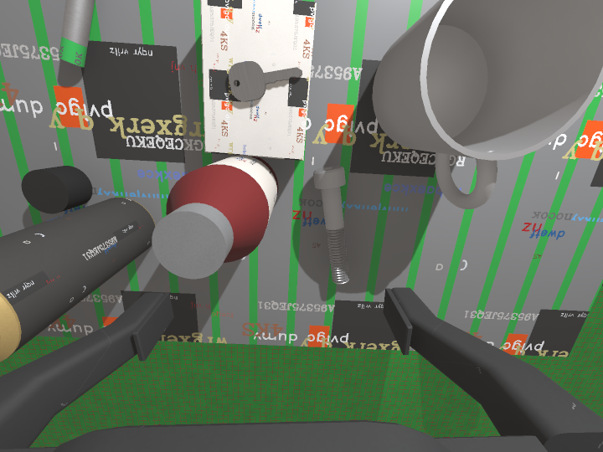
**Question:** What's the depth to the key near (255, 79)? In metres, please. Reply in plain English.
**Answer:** That's 0.175 metres.

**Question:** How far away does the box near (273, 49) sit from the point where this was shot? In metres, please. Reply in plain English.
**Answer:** About 0.173 metres.

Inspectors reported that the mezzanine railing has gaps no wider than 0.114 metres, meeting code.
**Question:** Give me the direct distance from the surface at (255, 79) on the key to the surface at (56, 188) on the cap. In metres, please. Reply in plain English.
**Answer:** Straight line: 0.172 metres.

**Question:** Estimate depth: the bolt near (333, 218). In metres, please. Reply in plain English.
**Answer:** Roughly 0.223 metres from the viewpoint.

